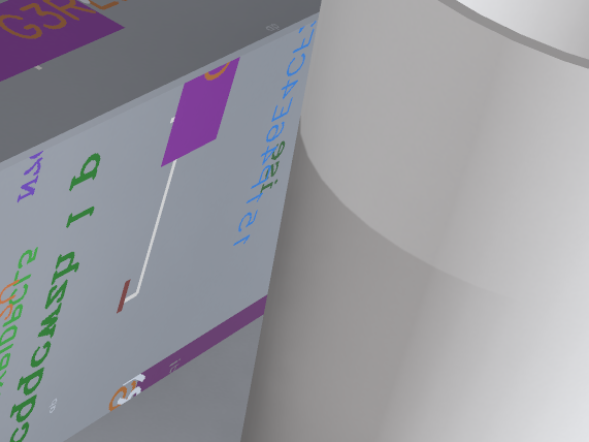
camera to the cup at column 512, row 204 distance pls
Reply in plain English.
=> Close to 35 cm.
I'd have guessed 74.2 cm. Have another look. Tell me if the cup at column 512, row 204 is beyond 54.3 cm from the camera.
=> No
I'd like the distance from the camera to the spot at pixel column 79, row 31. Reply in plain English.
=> The spot at pixel column 79, row 31 sits about 39.1 cm away.
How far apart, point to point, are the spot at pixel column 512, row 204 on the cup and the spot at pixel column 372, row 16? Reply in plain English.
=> 3.5 cm or so.
